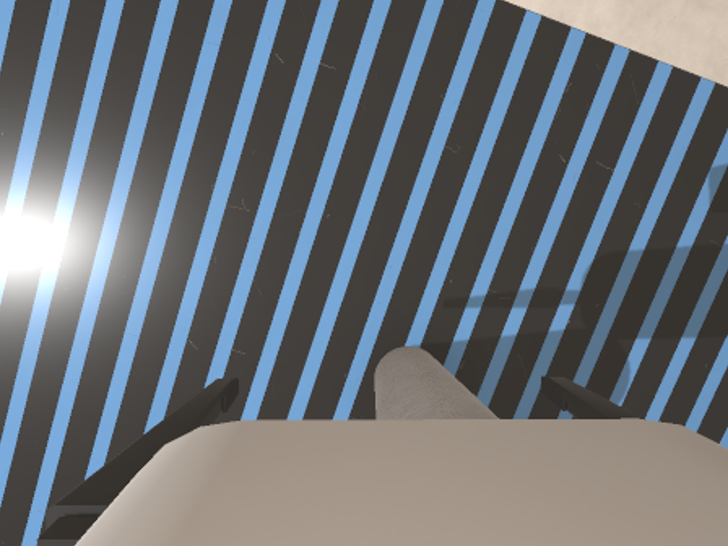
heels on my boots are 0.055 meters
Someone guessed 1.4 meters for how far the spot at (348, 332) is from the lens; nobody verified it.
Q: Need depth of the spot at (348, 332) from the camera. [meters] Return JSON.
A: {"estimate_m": 0.251}
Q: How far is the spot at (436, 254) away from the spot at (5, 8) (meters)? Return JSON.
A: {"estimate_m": 0.298}
